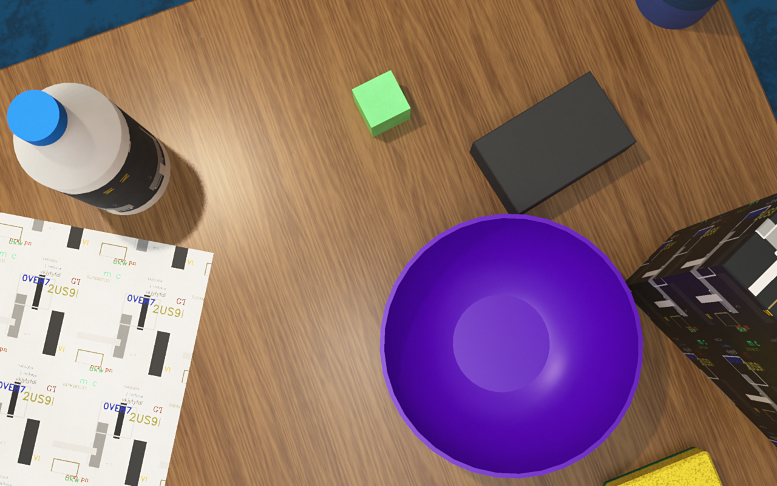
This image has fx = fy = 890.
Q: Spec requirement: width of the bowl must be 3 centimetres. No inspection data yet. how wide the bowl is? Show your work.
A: Distance ≈ 60.0 cm
Opposite edges: (380, 345), (642, 345)
Span in the image = 642 − 380 = 262 px
Physical span = distance × span in the image / focal length = 60.0 × 262 / 890 = 17.7 cm
